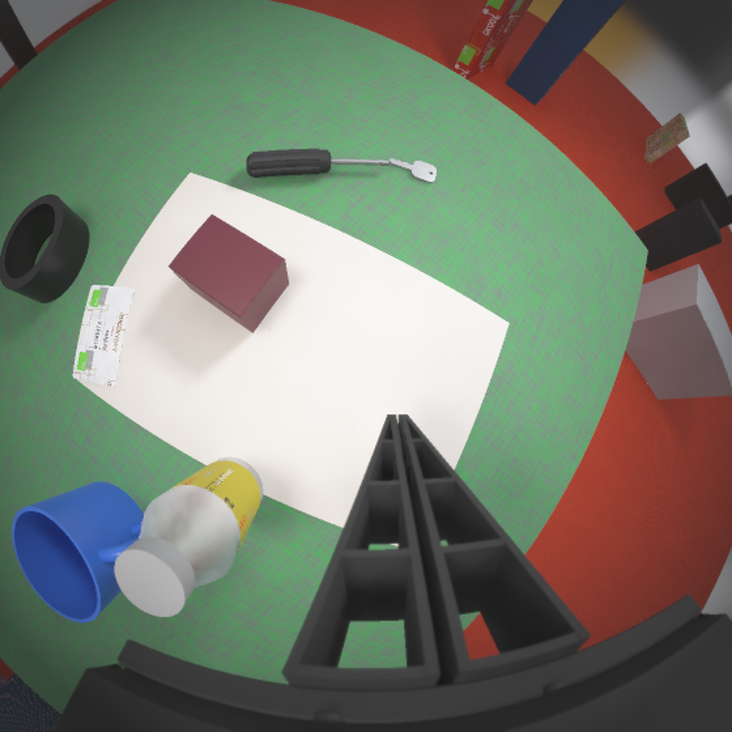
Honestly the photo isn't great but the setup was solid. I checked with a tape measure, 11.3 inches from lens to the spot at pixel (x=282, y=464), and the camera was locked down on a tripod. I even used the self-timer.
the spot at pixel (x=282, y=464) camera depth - 11.3 inches
